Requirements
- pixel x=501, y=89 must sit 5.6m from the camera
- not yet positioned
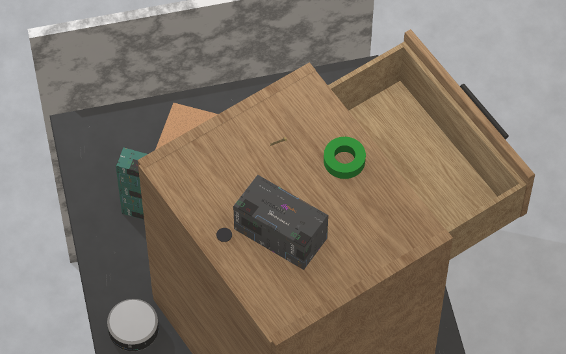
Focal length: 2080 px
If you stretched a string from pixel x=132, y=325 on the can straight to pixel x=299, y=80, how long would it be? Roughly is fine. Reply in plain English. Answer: Straight line: 0.5m.
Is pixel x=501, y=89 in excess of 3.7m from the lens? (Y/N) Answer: Y
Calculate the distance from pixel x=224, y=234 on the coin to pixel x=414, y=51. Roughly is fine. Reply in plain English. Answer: 0.5m or so.
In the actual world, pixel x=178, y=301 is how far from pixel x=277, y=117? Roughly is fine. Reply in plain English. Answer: ~0.4m
